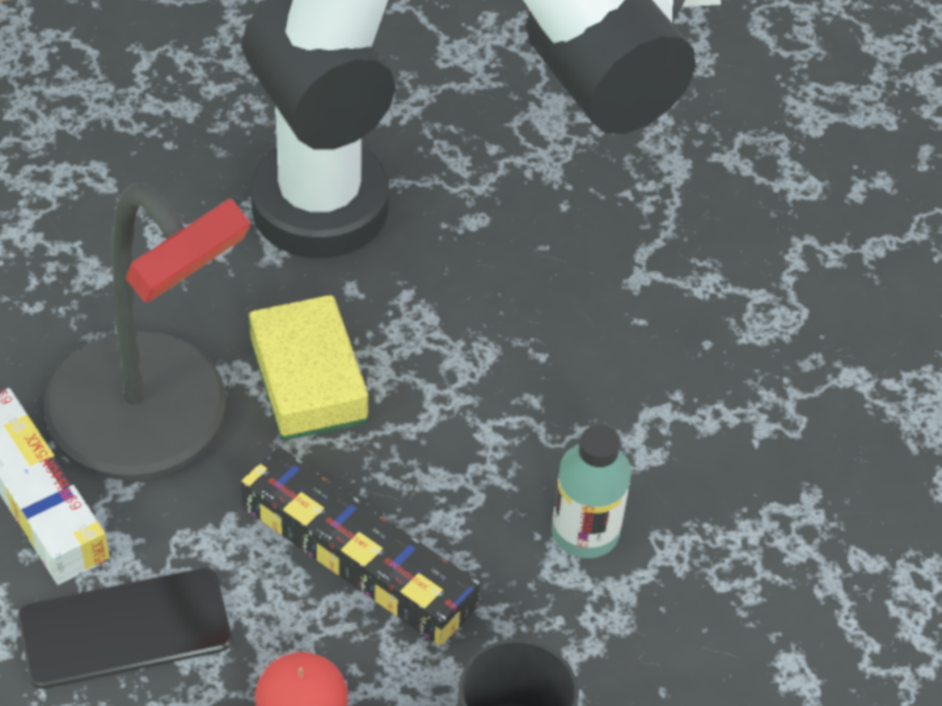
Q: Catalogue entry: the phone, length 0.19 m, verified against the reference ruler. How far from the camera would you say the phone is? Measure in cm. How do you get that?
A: True size = 19.0 cm (from the question)
Edge pixels: (24, 648), (224, 606)
Size in the image = √((224 - 24)² + (648 - 606)²) = 204 px
Focal length ≈ 2090 px
Distance = focal length · true size / size in the image = 2090 · 19.0 / 204 = 194.7 cm
